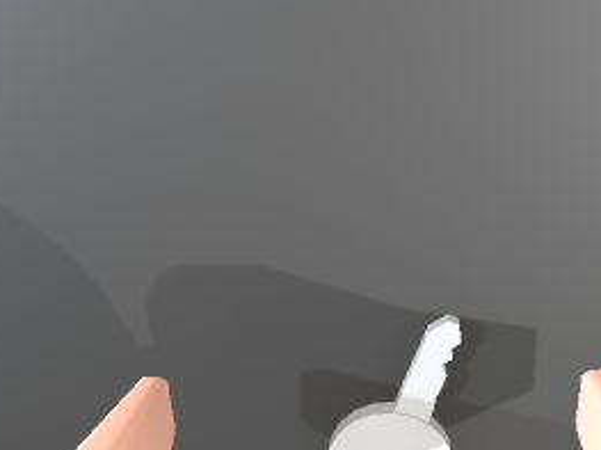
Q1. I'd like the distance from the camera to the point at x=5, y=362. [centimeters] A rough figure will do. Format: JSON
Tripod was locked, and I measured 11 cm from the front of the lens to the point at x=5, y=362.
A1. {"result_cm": 11}

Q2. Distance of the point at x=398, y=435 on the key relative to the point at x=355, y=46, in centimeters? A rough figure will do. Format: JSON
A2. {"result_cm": 5}

